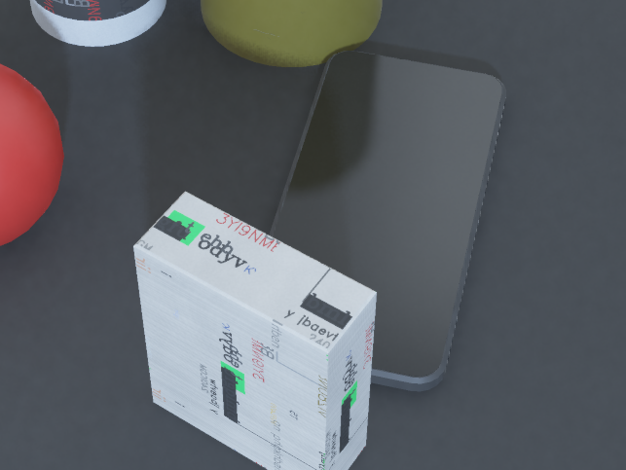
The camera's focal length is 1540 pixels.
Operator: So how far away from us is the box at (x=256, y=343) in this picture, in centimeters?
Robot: 47
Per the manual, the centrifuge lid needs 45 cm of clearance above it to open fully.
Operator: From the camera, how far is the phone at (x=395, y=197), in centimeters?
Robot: 60
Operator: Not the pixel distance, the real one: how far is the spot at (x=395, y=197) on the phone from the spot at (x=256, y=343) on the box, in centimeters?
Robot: 14
